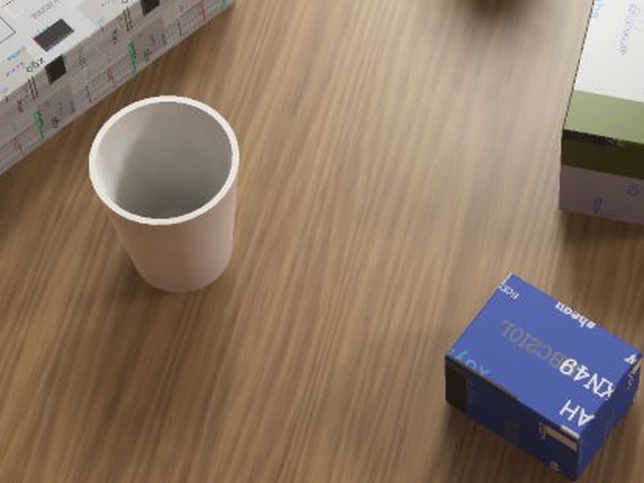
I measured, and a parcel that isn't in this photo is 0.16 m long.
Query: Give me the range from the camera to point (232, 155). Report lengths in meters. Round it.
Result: It's 1.2 m away.
